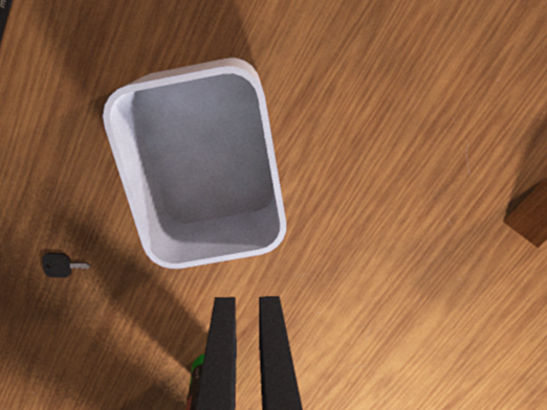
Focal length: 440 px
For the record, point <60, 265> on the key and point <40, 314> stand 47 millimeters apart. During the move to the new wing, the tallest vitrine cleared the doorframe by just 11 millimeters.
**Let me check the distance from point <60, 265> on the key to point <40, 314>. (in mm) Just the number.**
47

